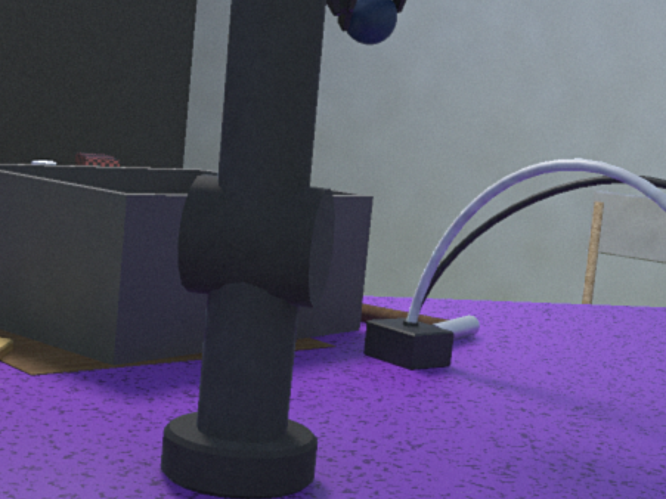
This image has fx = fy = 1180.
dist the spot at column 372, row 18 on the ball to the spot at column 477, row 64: 372 centimetres
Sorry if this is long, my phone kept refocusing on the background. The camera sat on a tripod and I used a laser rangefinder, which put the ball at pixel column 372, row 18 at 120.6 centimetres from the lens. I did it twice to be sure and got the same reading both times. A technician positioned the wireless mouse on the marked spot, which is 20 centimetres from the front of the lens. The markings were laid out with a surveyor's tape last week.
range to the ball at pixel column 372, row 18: 120.6 centimetres
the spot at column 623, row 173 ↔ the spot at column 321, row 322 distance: 46.2 centimetres
